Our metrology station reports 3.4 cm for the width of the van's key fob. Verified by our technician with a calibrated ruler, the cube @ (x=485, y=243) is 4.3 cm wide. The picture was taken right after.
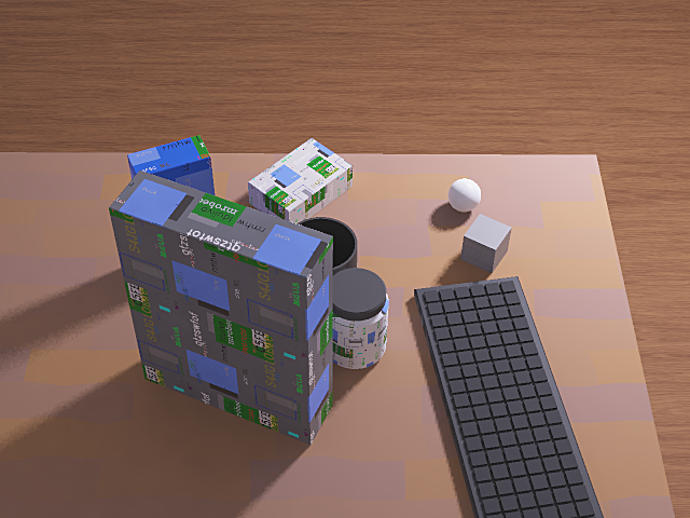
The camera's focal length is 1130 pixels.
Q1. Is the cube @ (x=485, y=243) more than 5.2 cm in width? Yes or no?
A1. No.

